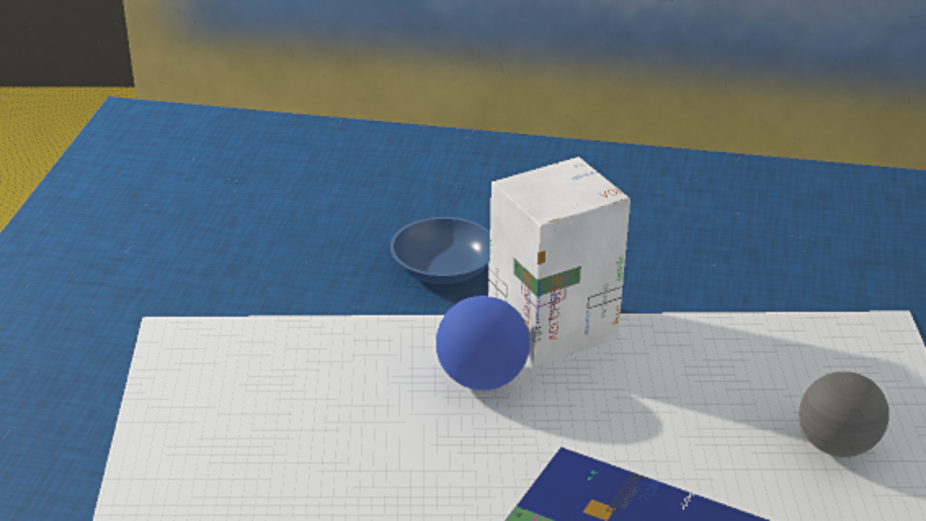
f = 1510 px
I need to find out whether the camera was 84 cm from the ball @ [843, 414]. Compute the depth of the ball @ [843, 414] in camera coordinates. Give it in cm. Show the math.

Real size: about 5.5 cm
Opposite edges: (813, 383), (874, 444)
Apparent size = sqrt((874 - 813)^2 + (444 - 383)^2) = 86 px
Depth = focal length * real size / apparent size = 1510 * 5.5 / 86 = 96.6 cm
